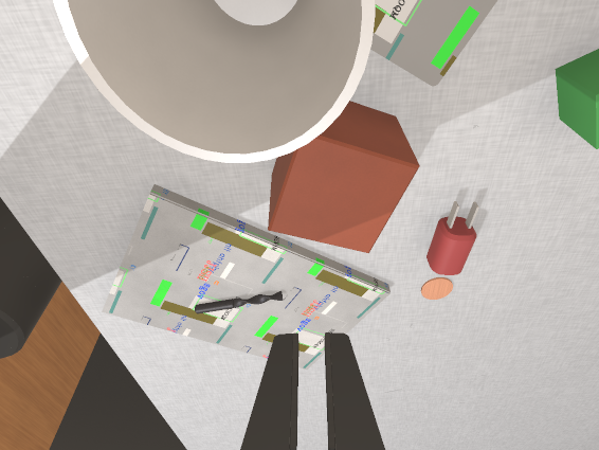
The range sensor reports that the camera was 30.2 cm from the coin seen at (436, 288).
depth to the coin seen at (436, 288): 30.2 cm
